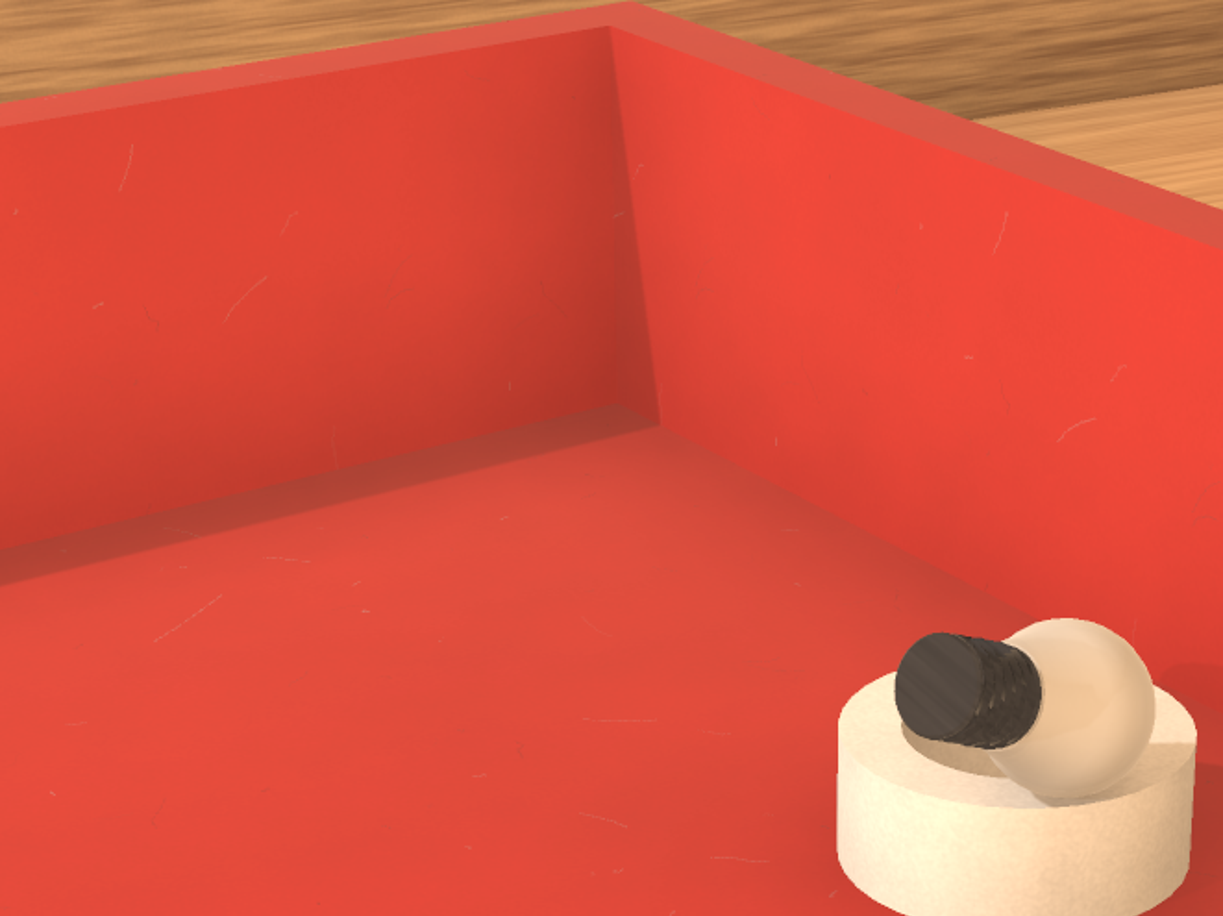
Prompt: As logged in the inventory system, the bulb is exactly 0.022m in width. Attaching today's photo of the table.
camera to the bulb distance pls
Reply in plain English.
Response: Relative to the camera, the bulb sits at a depth of 0.431m.

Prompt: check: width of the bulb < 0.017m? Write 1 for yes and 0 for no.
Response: 0

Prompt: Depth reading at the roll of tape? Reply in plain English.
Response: The depth of the roll of tape is 0.45m.

